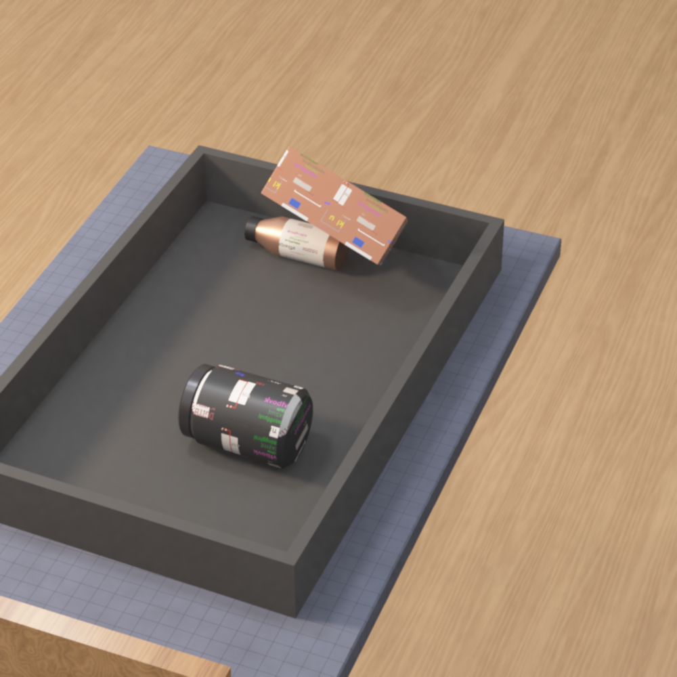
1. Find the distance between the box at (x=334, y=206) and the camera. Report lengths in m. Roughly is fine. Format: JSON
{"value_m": 2.1}
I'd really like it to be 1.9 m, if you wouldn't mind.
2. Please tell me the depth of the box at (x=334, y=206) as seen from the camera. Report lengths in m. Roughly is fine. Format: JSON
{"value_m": 2.1}
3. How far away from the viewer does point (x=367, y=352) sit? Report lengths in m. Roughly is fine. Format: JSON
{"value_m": 2.1}
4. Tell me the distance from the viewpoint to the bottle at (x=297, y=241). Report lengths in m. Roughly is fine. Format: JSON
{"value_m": 2.2}
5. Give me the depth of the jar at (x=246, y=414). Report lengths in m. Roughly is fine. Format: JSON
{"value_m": 2}
